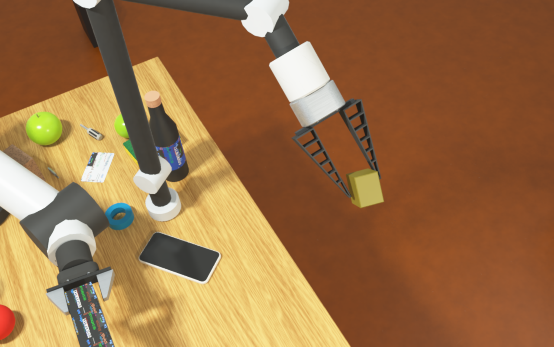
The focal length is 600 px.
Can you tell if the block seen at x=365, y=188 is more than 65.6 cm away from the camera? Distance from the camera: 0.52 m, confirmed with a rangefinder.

No.

